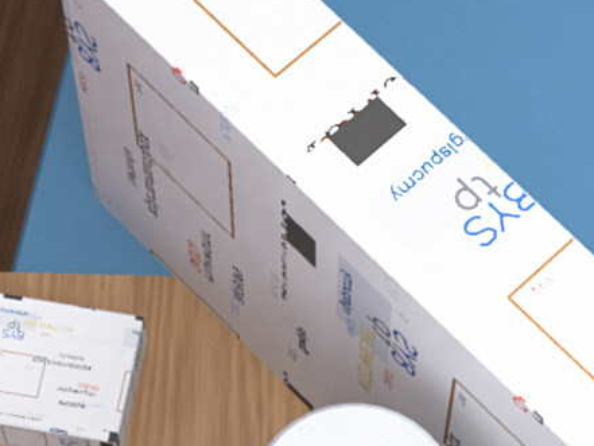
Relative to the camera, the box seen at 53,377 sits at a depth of 103.9 cm.
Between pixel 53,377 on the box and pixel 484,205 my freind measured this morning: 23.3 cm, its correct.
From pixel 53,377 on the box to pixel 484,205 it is 23.3 cm.
